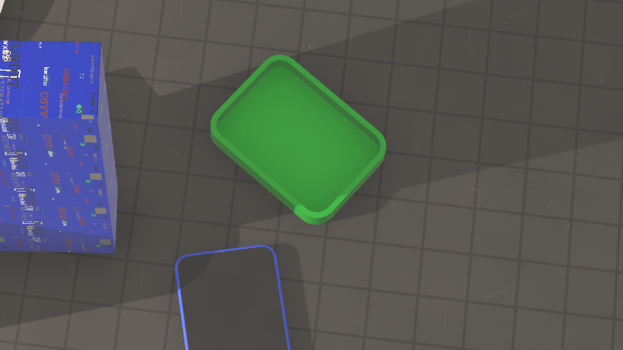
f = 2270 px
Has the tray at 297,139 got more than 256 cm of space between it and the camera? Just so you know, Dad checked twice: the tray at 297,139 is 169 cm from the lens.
no
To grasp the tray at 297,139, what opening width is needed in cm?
12
